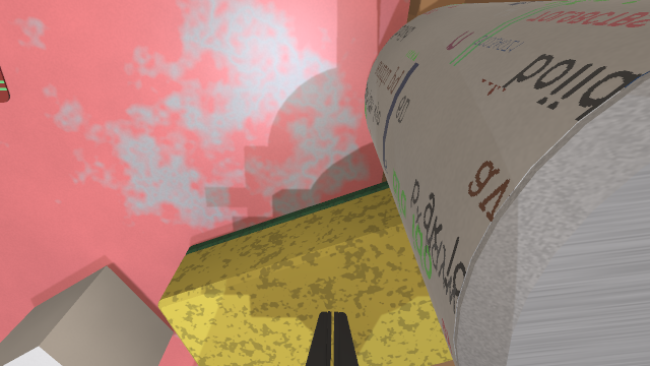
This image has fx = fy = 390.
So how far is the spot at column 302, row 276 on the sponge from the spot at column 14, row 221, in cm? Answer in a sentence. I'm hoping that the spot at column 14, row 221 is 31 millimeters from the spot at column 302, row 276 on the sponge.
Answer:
The spot at column 302, row 276 on the sponge and the spot at column 14, row 221 are 13.5 centimetres apart.
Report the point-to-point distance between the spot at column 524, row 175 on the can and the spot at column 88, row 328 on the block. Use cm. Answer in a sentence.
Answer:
In the real scene, the spot at column 524, row 175 on the can and the spot at column 88, row 328 on the block are separated by 17.8 centimetres, point to point.
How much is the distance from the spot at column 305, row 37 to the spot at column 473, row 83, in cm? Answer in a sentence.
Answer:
Going straight from the spot at column 305, row 37 to the spot at column 473, row 83 covers 9.6 centimetres.
